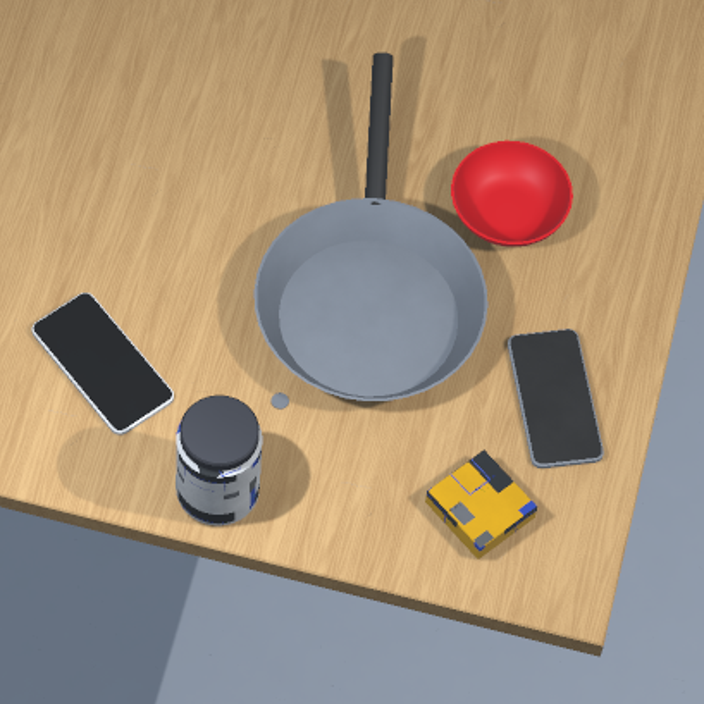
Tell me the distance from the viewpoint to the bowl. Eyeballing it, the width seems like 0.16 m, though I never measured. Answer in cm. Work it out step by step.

Real size ≈ 12.6 cm
Edges: (451, 194), (572, 194)
Size in pixels = 572 − 451 = 121 px
Focal length ≈ 3150 px
Depth = focal length × real size / size in pixels = 3150 × 12.6 / 121 = 328.0 cm
